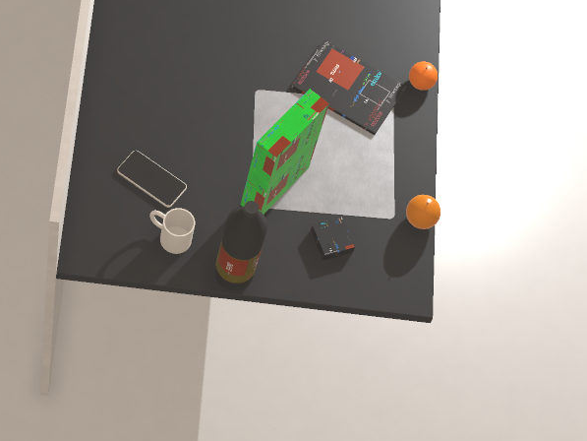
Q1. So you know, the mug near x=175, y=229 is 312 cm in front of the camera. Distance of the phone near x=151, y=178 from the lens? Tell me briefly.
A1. The depth is 316 cm.

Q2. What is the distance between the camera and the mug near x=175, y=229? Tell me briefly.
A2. It's 312 cm away.

